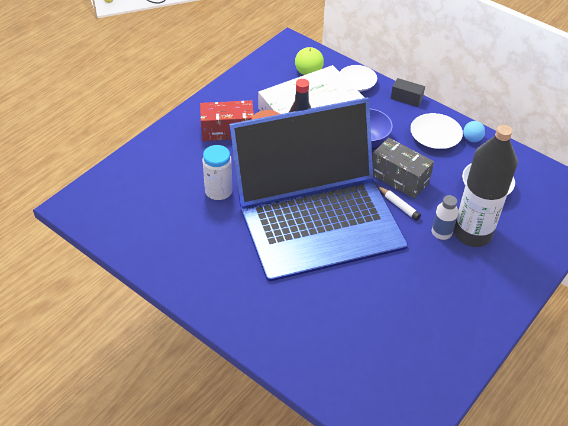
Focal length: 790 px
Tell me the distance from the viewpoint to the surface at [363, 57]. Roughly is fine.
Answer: roughly 2.4 m
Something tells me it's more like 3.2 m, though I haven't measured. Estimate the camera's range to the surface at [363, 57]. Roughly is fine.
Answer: roughly 2.4 m
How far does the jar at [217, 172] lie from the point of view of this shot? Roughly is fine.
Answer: roughly 1.8 m
